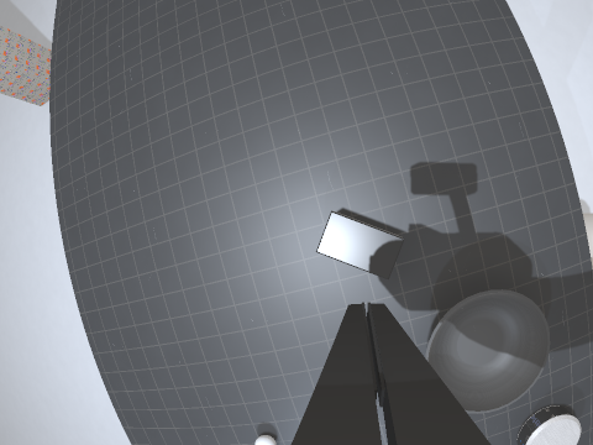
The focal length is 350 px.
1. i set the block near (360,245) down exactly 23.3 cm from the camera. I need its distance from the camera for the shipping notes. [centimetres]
23.3
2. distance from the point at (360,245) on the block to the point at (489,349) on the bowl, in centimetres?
14.5
